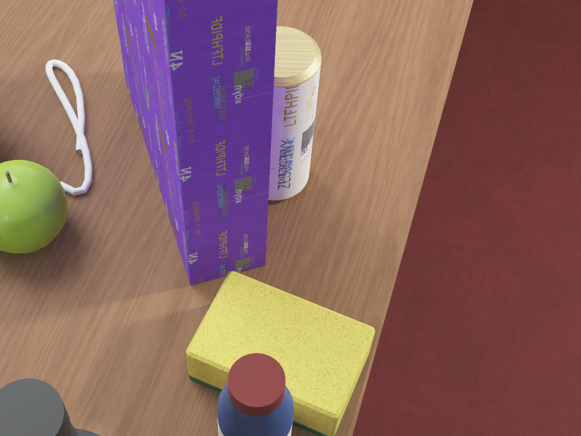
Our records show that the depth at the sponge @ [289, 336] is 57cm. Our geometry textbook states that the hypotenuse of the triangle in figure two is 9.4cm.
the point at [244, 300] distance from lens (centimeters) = 58.2
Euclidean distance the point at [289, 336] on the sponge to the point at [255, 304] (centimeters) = 3.1
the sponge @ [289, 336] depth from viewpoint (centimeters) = 57
